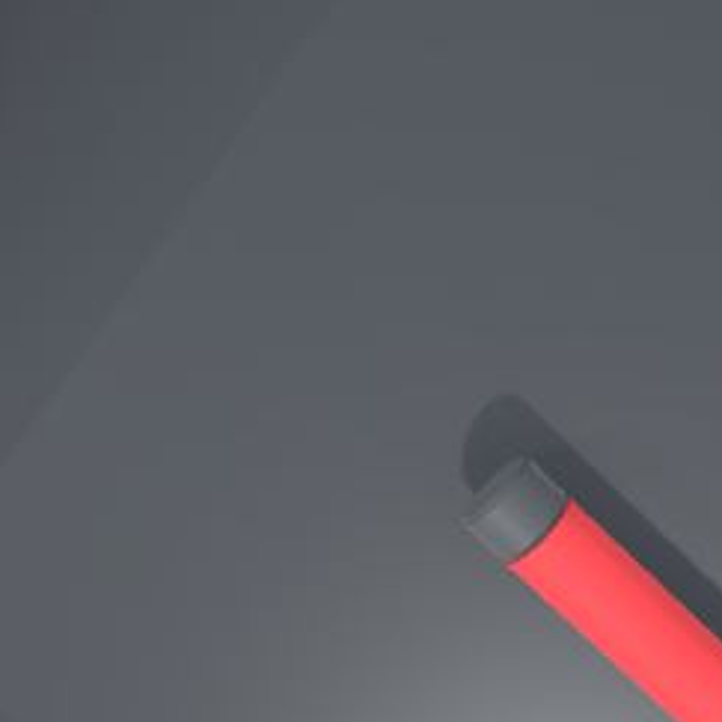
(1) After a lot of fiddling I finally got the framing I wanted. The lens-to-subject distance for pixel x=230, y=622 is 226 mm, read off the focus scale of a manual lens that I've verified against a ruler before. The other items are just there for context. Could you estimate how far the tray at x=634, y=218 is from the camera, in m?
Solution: Around 0.206 m
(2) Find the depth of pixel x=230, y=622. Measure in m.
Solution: 0.226 m
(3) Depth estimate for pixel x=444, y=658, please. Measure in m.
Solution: Around 0.223 m
